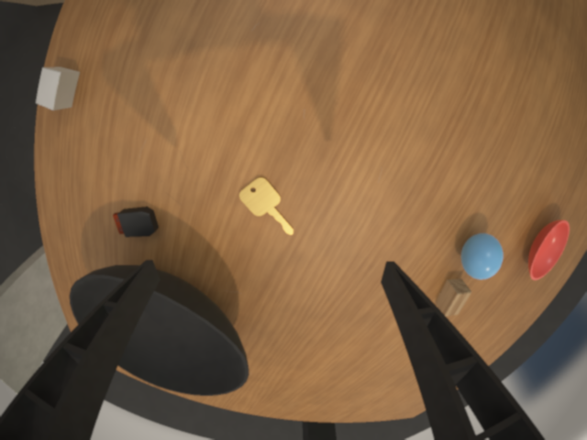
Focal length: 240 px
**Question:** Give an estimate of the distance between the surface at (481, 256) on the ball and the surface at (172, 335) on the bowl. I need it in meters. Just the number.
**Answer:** 0.326

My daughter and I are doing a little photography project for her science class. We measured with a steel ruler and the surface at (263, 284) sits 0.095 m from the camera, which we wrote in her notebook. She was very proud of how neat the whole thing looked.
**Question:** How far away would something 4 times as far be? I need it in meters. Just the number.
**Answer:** 0.38

